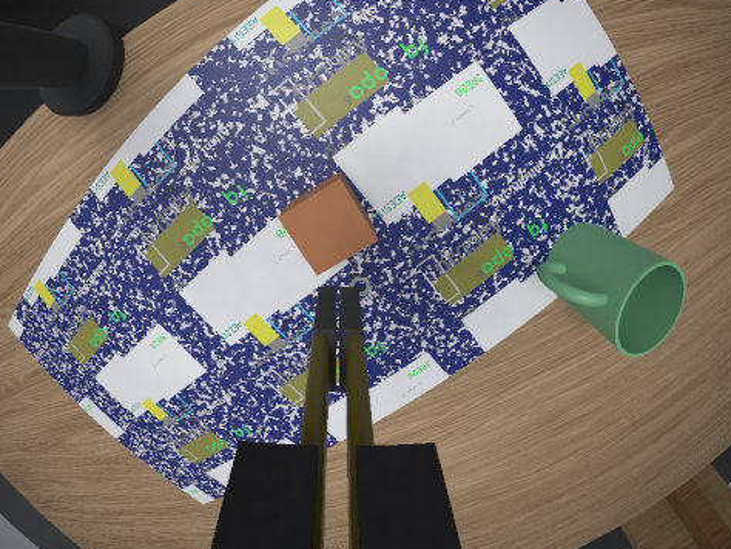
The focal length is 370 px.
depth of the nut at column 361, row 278 It's roughly 11.5 inches from the lens.
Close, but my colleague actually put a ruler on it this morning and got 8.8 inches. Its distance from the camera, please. Depth: 8.8 inches.
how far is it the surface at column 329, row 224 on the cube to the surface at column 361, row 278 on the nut 2.1 inches
